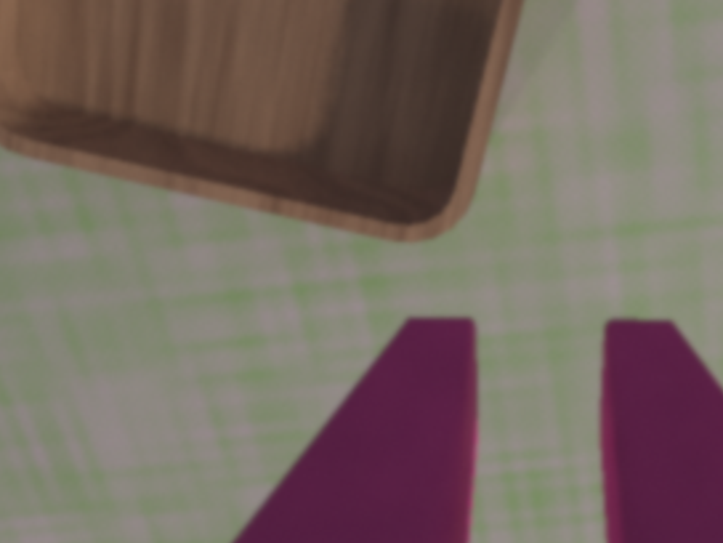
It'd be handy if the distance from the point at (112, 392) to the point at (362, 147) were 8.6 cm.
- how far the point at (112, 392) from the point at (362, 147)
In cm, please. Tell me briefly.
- Close to 7.7 cm.
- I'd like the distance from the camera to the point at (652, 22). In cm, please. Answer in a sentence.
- It's roughly 18.1 cm from the lens.
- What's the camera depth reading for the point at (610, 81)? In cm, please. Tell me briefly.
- 18.7 cm from the camera.
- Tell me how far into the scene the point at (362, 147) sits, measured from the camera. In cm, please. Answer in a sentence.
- I'd say 19.7 cm.
